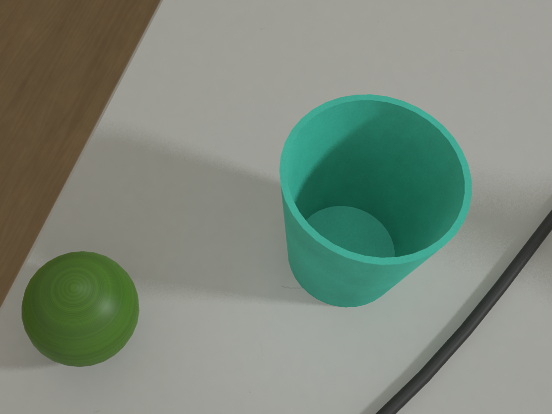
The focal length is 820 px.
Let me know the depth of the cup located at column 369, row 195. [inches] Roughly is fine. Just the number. 16
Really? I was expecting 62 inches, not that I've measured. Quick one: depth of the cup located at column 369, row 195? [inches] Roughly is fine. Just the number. 16
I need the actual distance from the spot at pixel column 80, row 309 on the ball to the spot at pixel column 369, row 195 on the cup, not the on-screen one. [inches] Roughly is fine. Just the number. 6
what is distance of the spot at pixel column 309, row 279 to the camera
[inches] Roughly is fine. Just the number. 15
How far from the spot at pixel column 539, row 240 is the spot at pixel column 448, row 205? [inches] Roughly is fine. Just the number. 3
